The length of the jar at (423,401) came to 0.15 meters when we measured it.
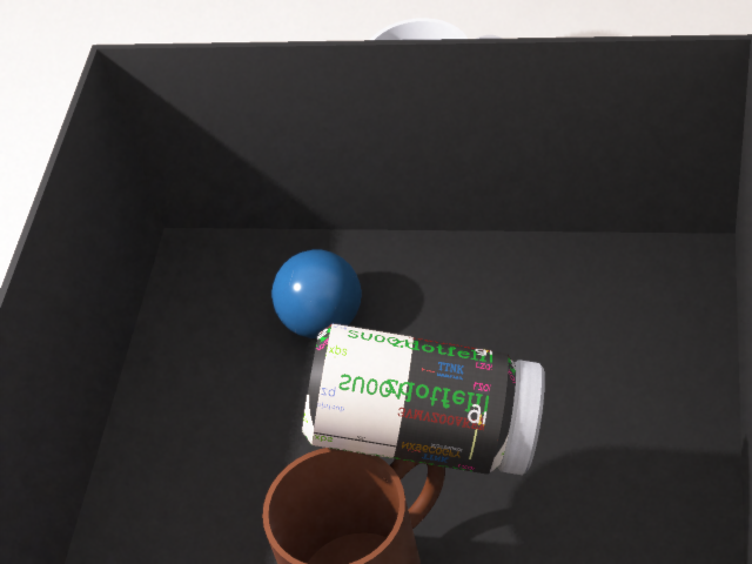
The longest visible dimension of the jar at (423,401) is 0.15 meters.
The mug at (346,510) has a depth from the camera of 1.034 meters.
